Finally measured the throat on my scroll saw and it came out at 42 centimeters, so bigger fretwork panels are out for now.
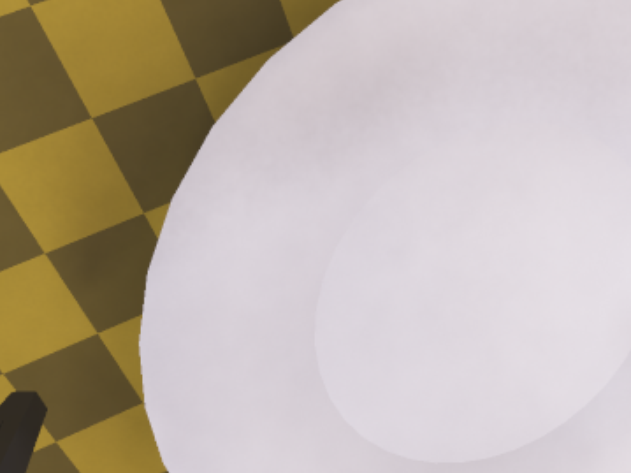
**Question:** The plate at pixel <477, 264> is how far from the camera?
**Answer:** 13.5 centimeters

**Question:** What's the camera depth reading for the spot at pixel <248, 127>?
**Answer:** 10.2 centimeters

